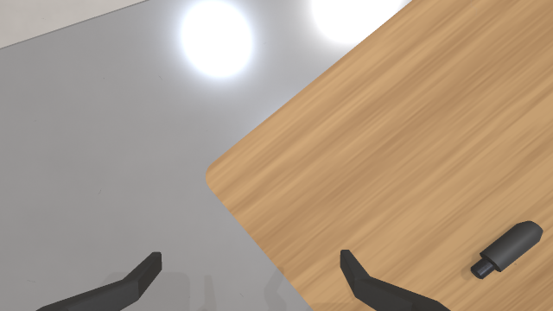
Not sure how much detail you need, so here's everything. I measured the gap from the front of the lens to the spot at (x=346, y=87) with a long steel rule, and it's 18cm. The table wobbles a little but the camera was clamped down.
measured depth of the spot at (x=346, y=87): 18cm
